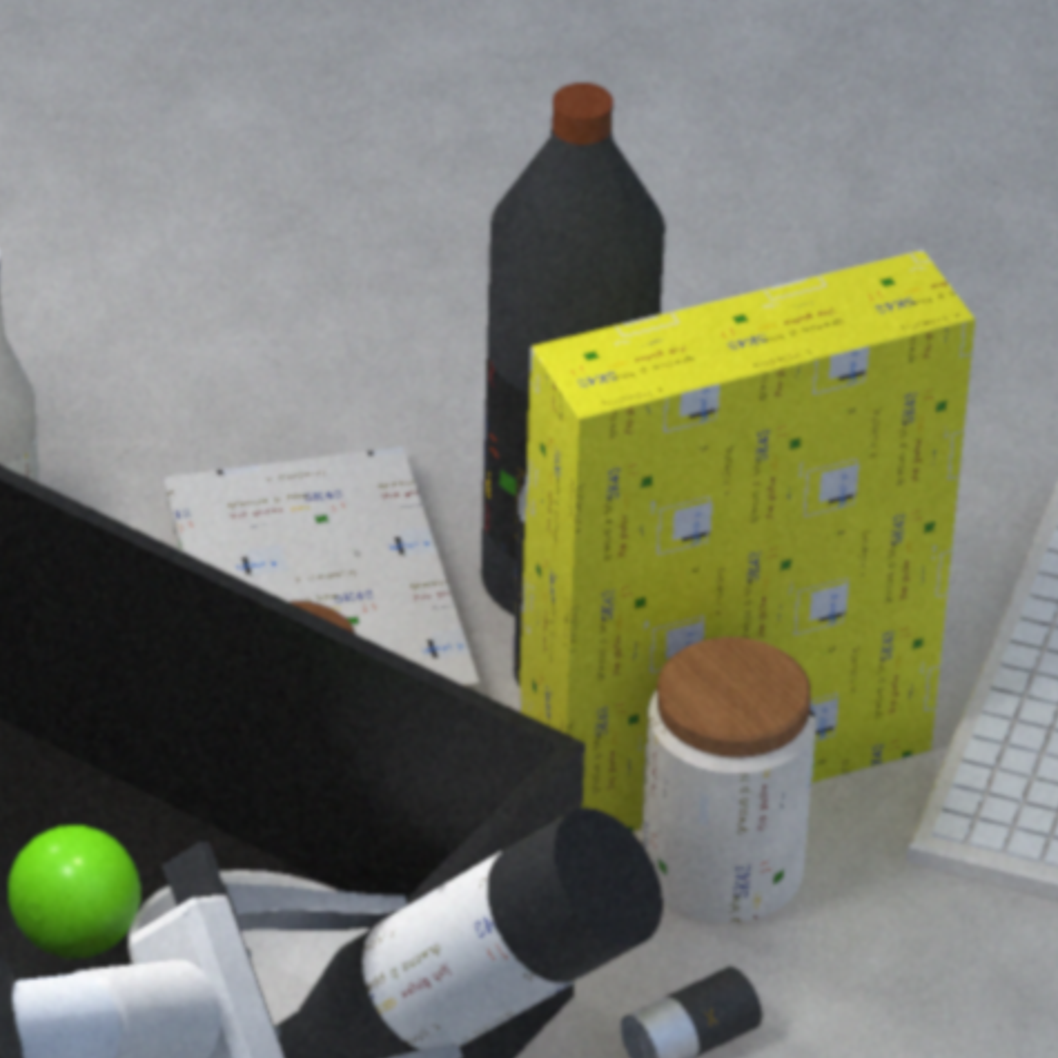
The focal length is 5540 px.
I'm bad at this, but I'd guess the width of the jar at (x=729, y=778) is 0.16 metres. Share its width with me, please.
0.08 metres wide.
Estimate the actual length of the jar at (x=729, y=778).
Roughly 0.14 metres at its longest.
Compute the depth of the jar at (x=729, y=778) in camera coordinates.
Around 2.66 metres.
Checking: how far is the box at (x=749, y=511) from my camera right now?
2.66 metres from the camera.
